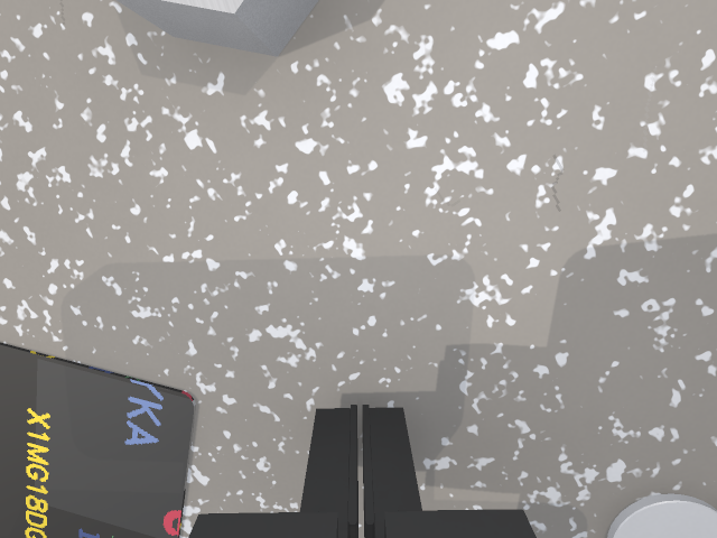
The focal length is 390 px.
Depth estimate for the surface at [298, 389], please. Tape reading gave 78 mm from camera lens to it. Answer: 78 mm
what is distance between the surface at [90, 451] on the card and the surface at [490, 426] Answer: 85 mm
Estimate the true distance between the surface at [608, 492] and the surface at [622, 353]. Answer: 28 mm
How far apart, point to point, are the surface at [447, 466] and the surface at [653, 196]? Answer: 61 mm
